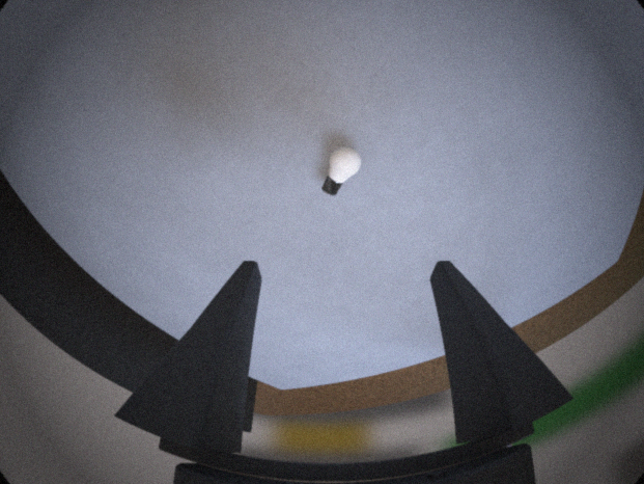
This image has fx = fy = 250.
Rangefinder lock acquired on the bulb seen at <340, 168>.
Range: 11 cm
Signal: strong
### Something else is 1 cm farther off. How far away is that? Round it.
It works out to 12 cm.

